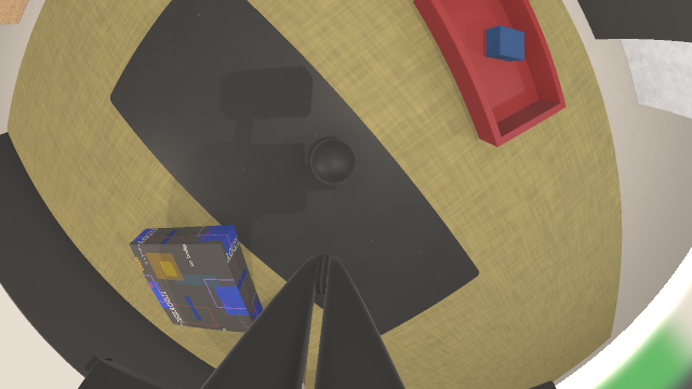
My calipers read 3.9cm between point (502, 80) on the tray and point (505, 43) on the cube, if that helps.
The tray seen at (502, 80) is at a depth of 18.6cm.
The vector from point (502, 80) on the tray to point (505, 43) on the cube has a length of 3.9cm.
